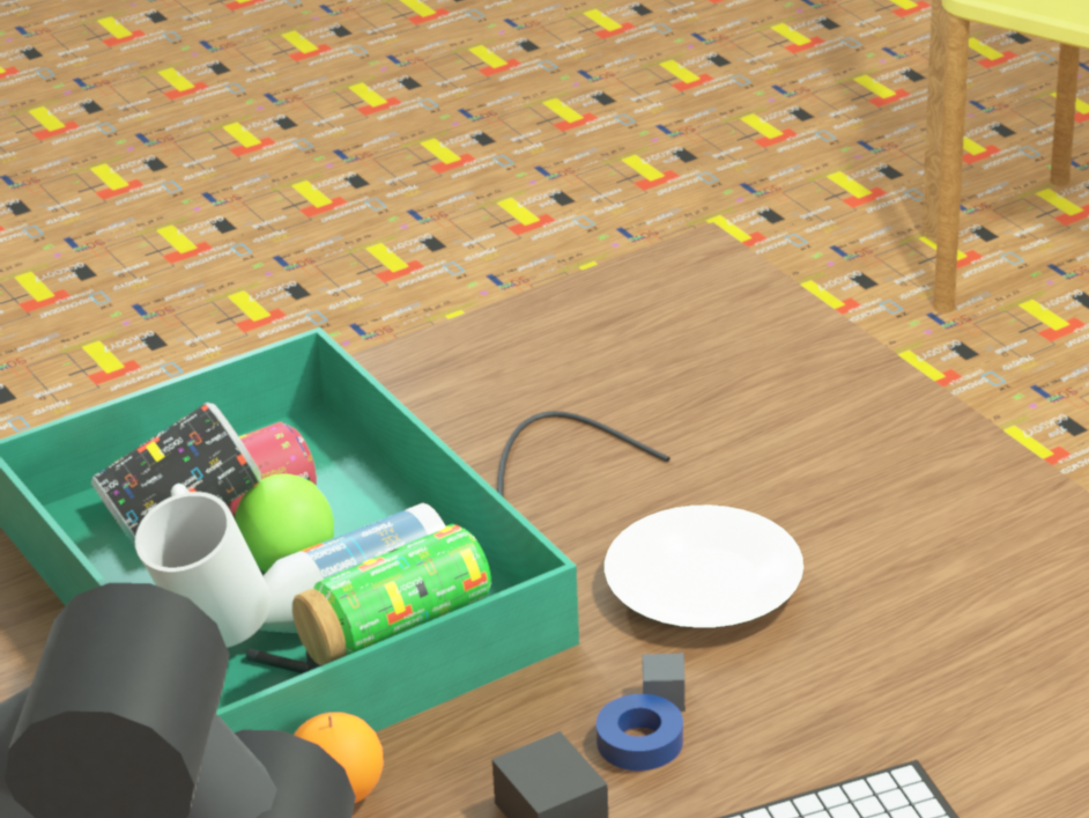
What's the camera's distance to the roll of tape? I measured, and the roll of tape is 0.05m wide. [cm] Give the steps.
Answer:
True size = 5.0 cm (given)
Endpoints: (597, 732), (682, 732)
Apparent size = 682 - 597 = 85 px
Focal length: about 2870 px
Depth = focal length * true size / apparent size = 2870 * 5.0 / 85 = 168.8 cm
